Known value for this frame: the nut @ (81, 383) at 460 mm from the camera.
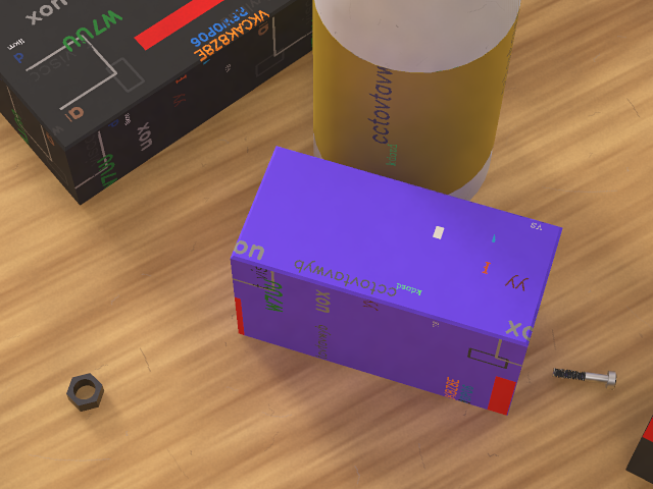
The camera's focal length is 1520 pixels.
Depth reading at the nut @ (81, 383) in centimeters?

46 centimeters

